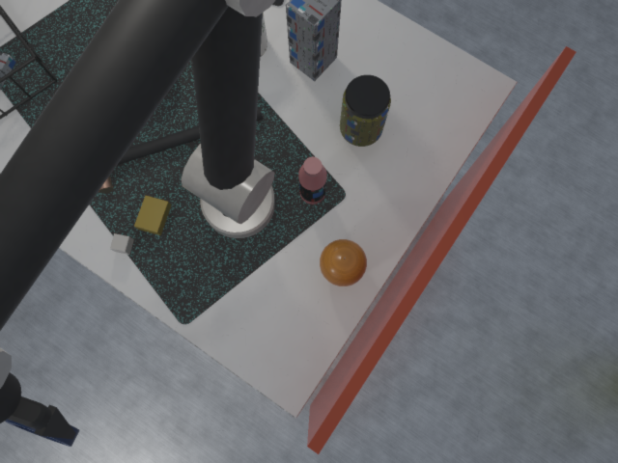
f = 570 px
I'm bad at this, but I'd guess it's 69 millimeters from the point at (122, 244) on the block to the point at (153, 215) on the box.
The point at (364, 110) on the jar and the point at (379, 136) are 128 millimeters apart.
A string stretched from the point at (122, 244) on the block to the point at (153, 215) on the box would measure 74 millimeters.
